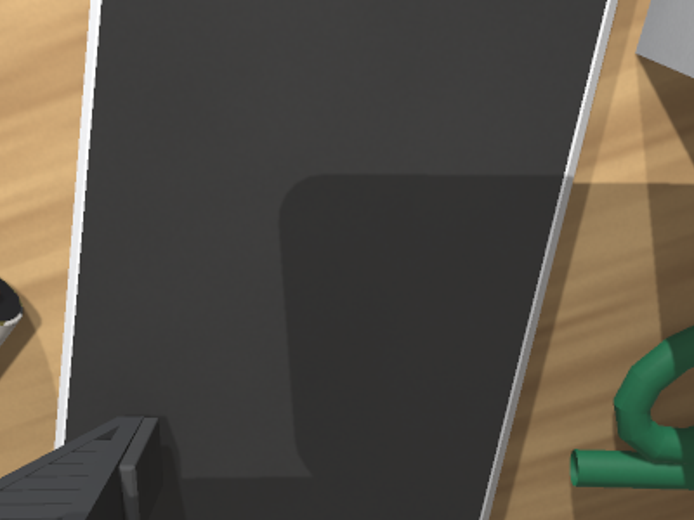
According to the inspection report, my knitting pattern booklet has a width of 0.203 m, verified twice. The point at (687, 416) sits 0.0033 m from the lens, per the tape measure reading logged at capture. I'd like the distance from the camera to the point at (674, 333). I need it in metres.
0.15 m
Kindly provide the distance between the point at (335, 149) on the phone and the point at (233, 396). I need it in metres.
0.044 m
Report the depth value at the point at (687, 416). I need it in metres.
Roughly 0.155 m. The 0.0033 m figure must have the wrong number or unit.
